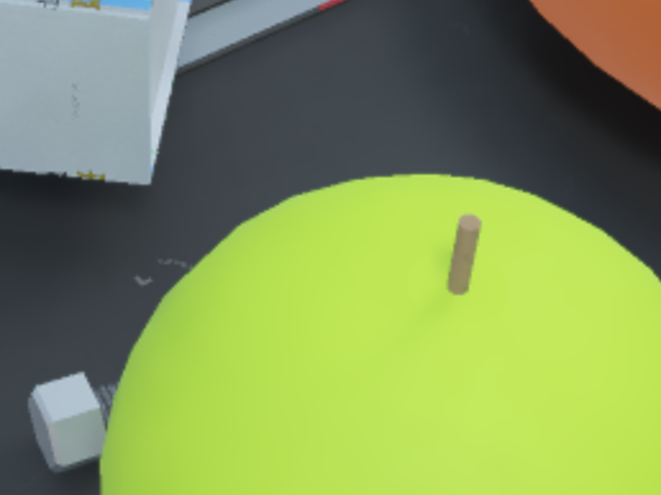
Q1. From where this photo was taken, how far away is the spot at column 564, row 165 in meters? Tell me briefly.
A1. Depth: 0.31 metres.

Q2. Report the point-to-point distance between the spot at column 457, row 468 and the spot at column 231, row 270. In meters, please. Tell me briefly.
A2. Around 0.039 metres.

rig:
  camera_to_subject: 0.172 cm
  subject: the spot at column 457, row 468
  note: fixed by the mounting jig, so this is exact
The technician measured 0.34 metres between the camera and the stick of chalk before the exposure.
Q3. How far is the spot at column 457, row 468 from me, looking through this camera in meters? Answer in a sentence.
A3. That 0.172 cm doesn't fit this picture. I'd estimate 0.172 metres.

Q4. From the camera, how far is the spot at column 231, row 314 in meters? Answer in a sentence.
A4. It's 0.188 metres away.

